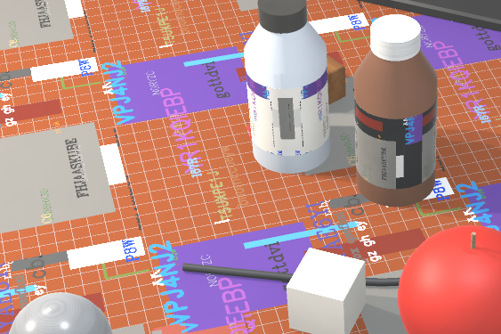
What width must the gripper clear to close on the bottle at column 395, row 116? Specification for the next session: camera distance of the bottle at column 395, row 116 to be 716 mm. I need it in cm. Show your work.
Distance from the camera: about 88.3 cm
Edge pixels: (354, 110), (436, 110)
Size in pixels = 436 - 354 = 82 px
Focal length: about 1430 px
True size = distance from the camera * size in pixels / focal length = 88.3 * 82 / 1430 = 5.1 cm
